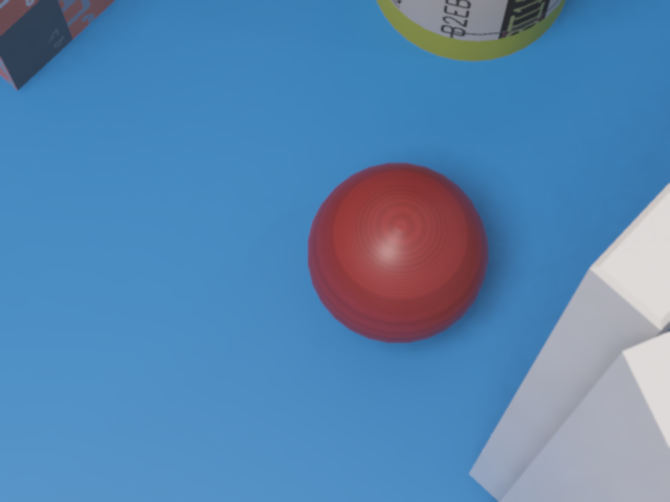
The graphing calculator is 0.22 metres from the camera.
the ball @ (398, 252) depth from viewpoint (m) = 0.39
